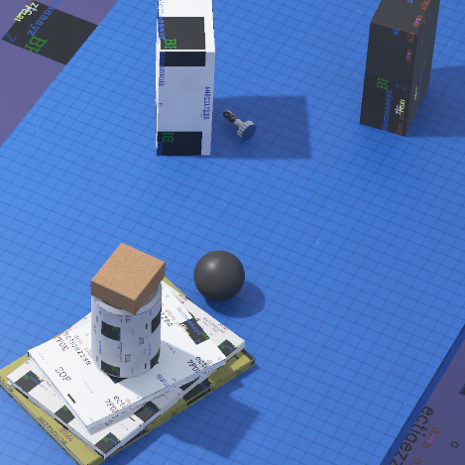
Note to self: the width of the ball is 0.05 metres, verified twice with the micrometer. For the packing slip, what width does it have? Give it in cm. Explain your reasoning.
Physical size = 5.0 cm, as given
Answer: 5.0 cm
